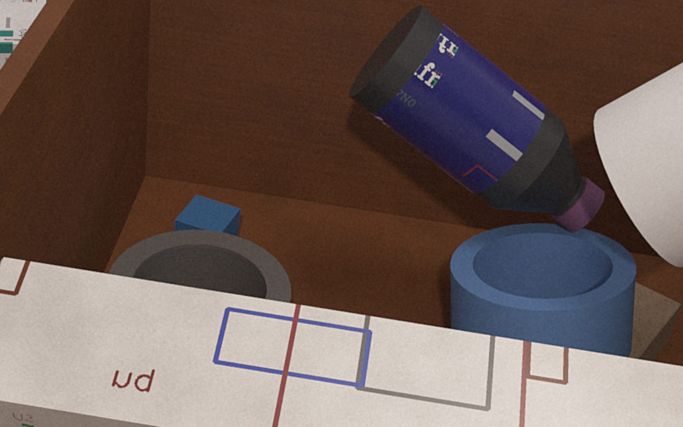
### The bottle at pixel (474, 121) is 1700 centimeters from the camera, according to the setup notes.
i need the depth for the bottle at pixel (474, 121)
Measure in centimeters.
1700 centimeters can't be right. It looks like about 66.9 centimeters.

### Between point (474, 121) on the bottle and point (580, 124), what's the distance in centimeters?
around 16 centimeters

